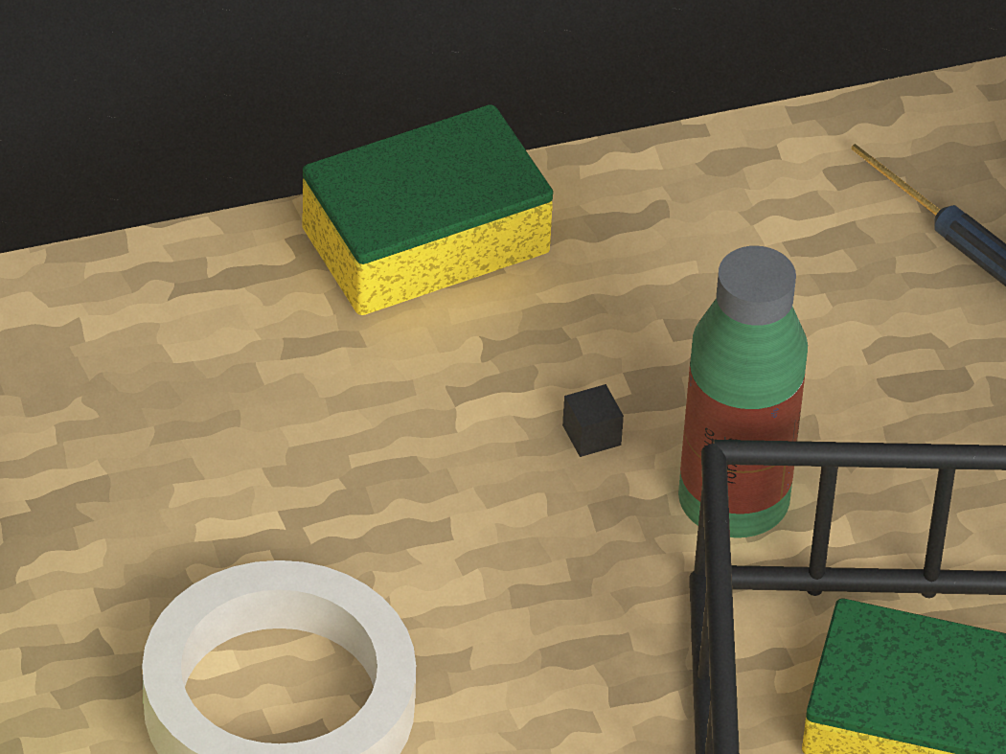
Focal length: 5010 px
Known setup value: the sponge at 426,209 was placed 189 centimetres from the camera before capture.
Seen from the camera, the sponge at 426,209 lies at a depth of 189 centimetres.
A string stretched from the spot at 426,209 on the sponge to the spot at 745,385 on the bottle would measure 18 centimetres.
